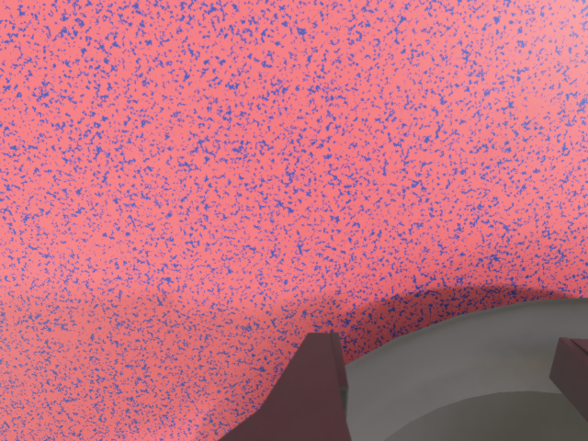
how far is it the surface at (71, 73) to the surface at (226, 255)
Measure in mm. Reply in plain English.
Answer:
82 mm
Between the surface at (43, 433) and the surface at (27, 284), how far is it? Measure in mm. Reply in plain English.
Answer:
approx 75 mm
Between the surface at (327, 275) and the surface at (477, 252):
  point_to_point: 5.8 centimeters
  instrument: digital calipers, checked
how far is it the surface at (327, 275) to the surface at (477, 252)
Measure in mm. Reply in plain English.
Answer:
58 mm, as you mentioned.
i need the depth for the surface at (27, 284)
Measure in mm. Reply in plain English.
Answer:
It's 162 mm away.
